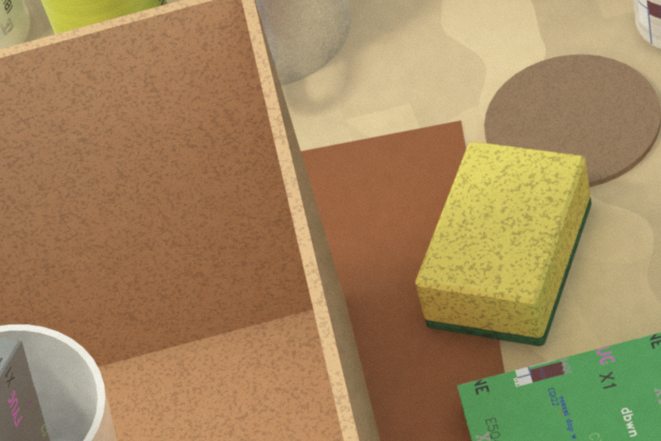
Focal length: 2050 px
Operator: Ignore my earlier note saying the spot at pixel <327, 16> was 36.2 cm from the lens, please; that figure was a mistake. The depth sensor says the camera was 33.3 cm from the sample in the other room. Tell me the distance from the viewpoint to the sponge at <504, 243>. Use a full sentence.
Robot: The depth of the sponge at <504, 243> is 98.9 cm.
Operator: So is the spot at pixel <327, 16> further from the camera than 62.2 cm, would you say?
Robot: Yes
